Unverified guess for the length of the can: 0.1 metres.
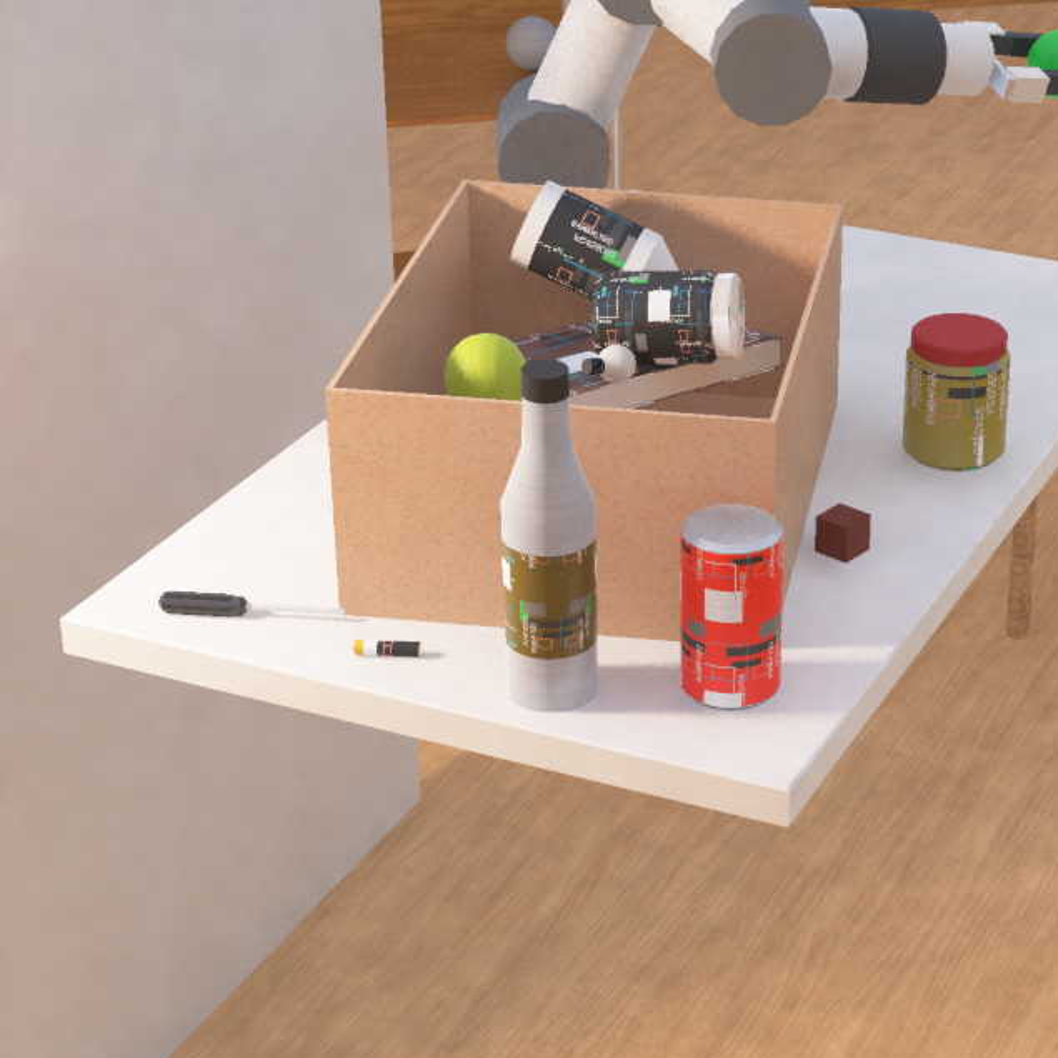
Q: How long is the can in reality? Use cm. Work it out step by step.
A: Depth ≈ 183.1 cm
Endpoints: (731, 504), (731, 708)
Size in the image = 708 - 504 = 204 px
Focal length ≈ 2820 px
True size = depth · size in the image / focal length = 183.1 · 204 / 2820 = 13.2 cm
